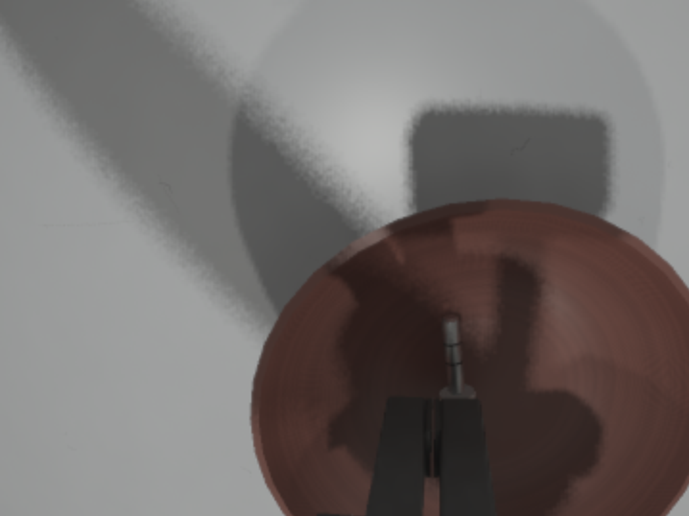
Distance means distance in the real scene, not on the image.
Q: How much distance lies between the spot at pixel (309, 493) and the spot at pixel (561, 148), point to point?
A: ~157 millimeters
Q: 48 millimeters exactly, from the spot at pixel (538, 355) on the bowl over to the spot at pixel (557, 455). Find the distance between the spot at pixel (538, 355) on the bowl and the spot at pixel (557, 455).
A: 48 millimeters
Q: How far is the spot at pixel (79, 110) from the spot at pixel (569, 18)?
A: ~201 millimeters
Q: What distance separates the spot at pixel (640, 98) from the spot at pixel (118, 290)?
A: ~226 millimeters
